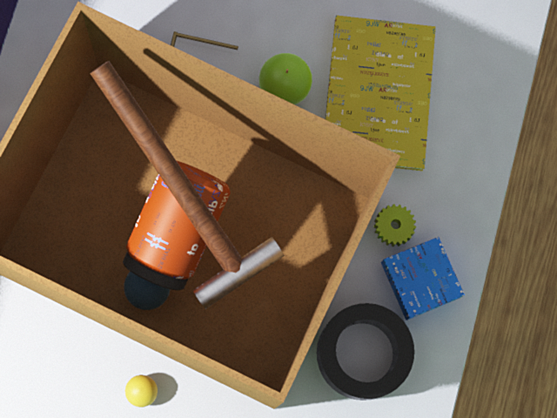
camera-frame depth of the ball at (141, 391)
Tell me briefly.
1.47 m.

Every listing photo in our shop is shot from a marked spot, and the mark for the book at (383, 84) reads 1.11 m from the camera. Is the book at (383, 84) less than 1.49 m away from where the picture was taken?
yes

